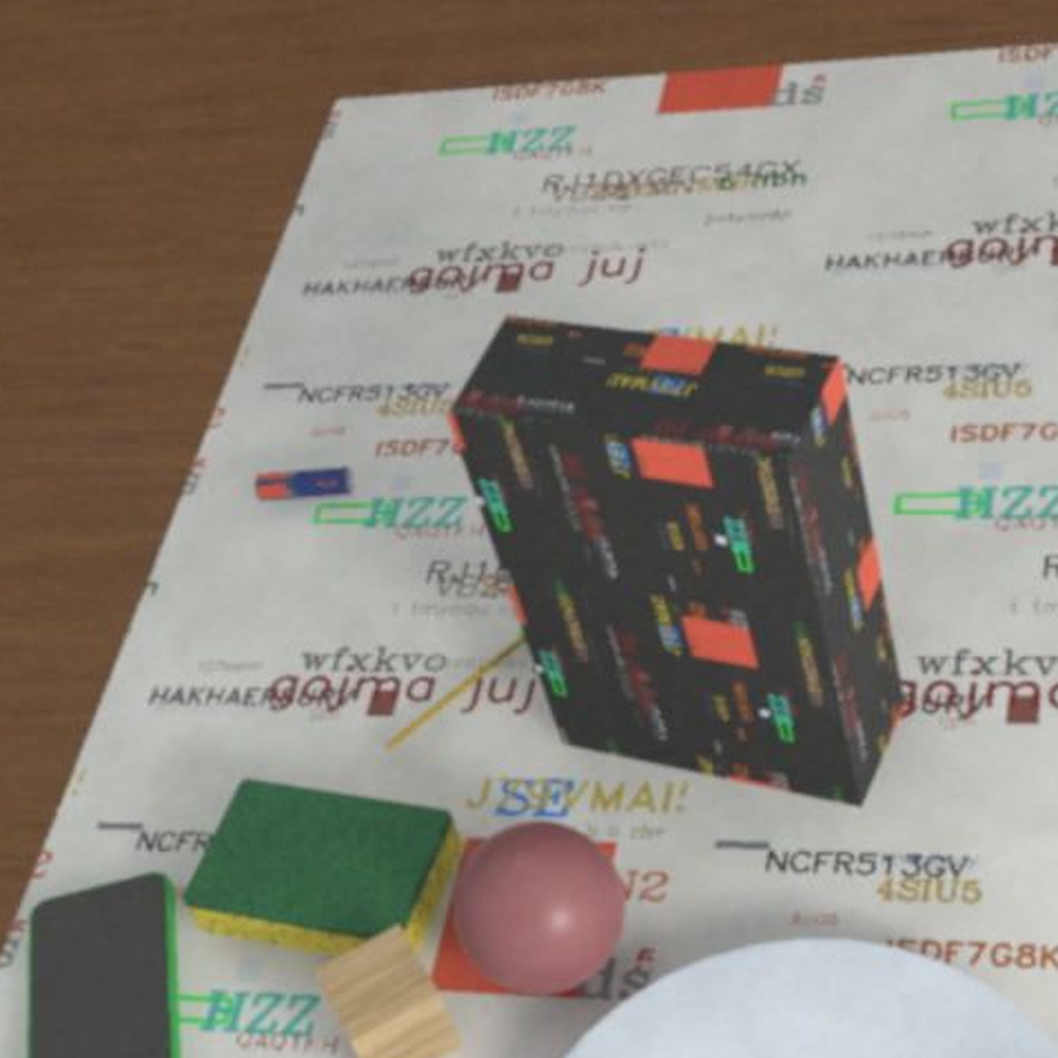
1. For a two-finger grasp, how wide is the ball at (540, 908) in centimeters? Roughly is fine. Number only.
7
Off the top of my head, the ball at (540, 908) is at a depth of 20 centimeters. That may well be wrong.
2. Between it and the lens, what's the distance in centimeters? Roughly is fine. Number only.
99
